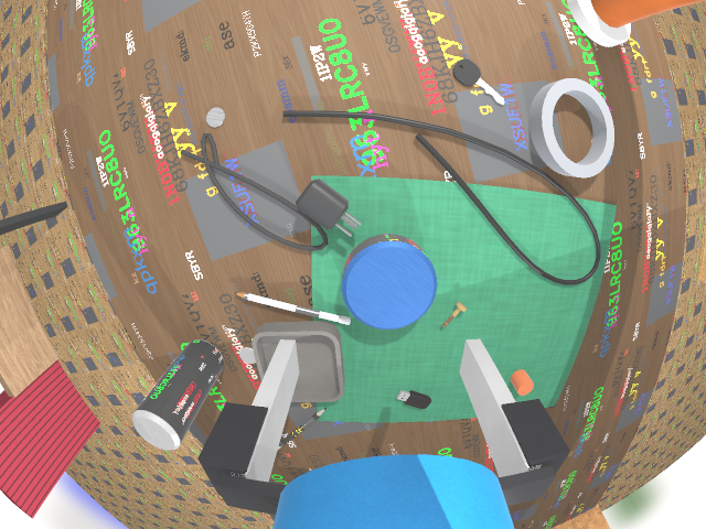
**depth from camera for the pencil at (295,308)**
around 305 mm

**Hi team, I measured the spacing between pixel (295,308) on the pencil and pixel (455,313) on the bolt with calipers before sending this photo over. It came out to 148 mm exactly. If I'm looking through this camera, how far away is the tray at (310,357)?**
around 300 mm

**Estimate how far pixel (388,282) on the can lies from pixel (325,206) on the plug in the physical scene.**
around 76 mm

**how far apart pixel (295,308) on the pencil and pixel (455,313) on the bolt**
148 mm

